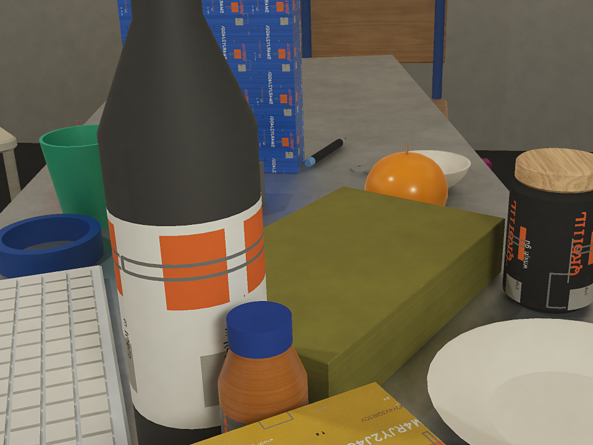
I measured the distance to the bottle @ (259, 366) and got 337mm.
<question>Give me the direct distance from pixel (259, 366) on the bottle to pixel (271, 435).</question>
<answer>In the real scene, pixel (259, 366) on the bottle and pixel (271, 435) are separated by 32mm, point to point.</answer>
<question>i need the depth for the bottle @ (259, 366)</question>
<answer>The distance from the camera to the bottle @ (259, 366) is 337mm.</answer>
